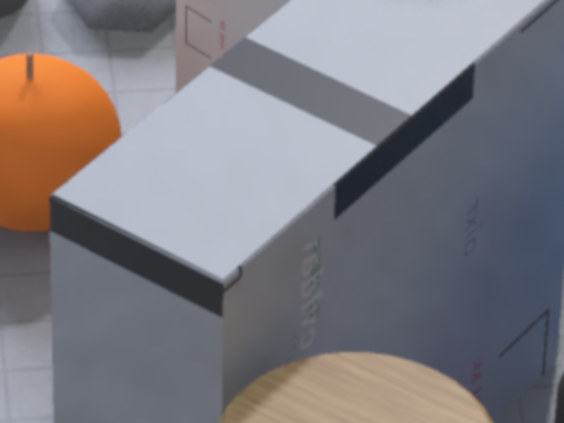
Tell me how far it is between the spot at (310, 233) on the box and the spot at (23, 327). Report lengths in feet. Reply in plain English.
A string stretched from the spot at (310, 233) on the box to the spot at (23, 327) would measure 0.7 feet.
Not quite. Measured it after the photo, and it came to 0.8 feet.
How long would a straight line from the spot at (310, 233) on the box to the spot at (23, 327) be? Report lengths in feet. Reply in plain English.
As the crow flies, the spot at (310, 233) on the box to the spot at (23, 327) is 0.8 feet.
